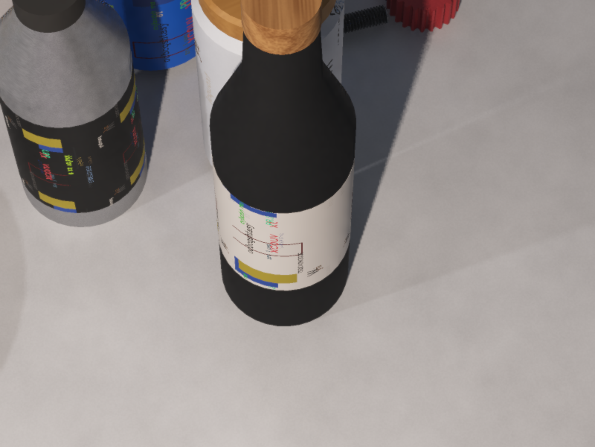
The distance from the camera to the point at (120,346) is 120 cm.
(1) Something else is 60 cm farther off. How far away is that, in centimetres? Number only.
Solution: 180
